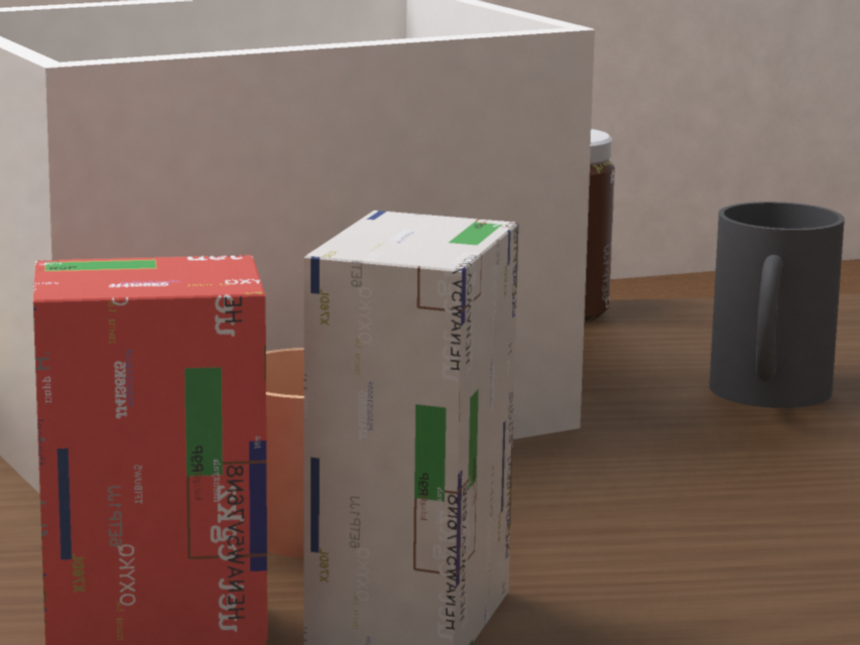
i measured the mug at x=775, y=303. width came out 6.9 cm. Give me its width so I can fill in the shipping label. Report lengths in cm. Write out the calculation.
Real size = 6.9 cm (as stated)
No estimate is needed, so the answer is 6.9 cm.
